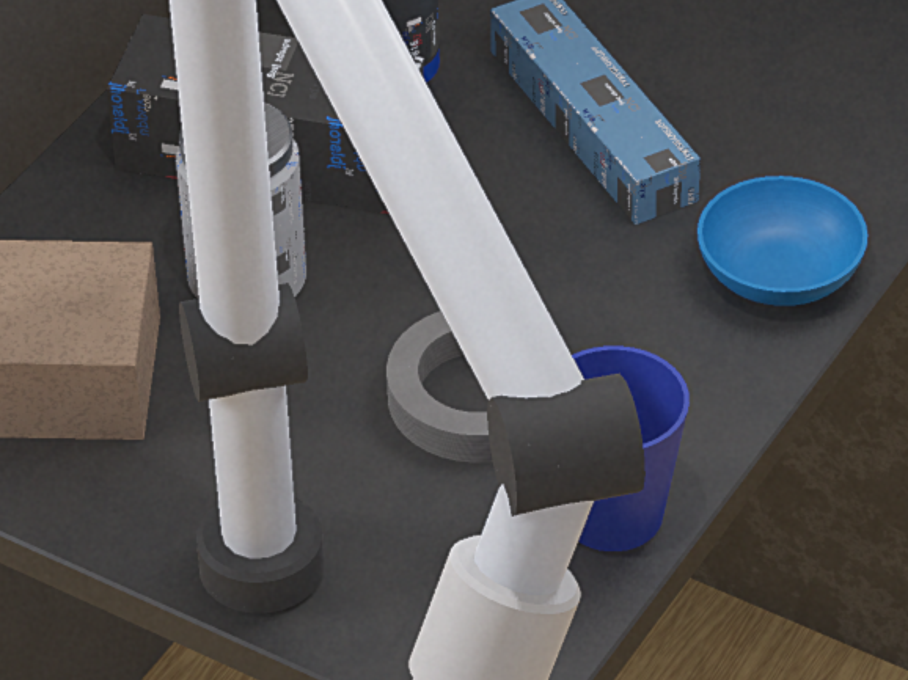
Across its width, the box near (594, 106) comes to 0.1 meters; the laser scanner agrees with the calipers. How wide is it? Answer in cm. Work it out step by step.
True span ~ 10.0 cm (as stated)
Answer: 10.0 cm
